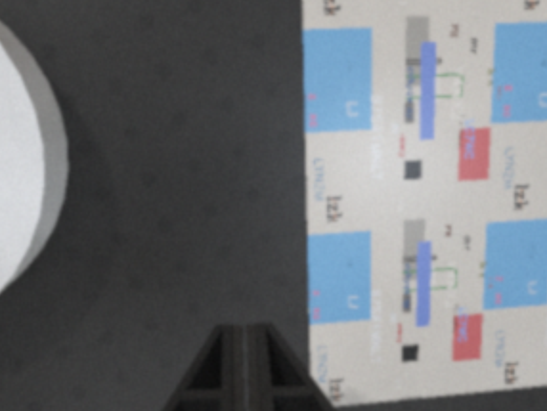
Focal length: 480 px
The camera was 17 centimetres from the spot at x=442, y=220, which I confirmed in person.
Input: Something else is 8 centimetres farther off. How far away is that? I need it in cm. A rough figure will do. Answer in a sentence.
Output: That would be 25 centimetres.
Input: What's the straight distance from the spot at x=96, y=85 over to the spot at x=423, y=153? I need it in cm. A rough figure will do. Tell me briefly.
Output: 11 centimetres
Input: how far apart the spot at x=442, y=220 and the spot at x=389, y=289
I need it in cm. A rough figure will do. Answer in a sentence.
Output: I get 3 centimetres.
